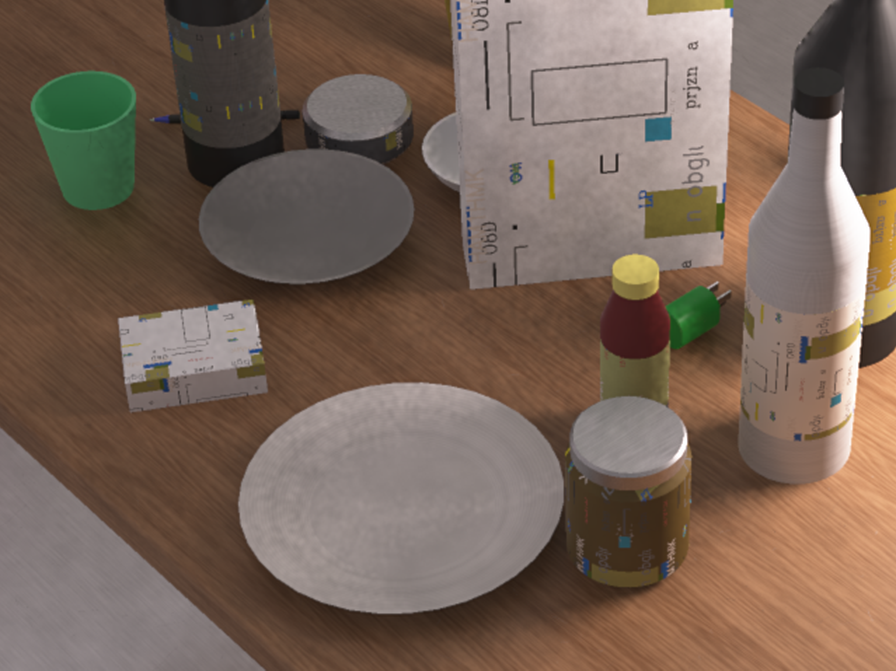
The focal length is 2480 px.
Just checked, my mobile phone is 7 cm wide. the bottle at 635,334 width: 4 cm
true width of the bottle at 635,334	4 cm
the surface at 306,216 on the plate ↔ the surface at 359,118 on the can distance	8 cm
